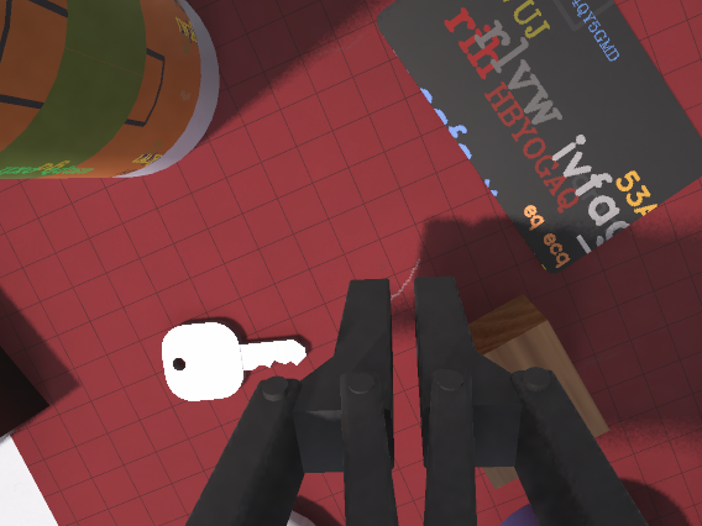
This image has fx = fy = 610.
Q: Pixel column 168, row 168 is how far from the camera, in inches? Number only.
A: 6.8
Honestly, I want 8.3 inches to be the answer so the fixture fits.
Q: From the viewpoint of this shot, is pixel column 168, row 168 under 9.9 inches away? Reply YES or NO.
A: YES.
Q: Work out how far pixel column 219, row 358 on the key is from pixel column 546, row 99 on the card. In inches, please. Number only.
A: 4.6
